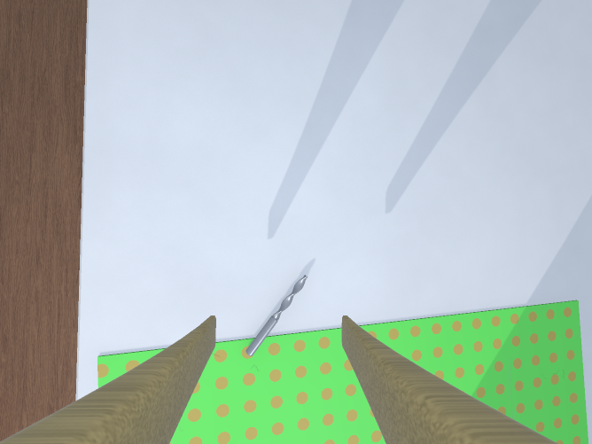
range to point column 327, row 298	6.8 inches
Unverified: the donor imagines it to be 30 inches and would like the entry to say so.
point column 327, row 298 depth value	6.8 inches
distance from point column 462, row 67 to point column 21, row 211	40.9 inches
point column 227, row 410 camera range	6.2 inches
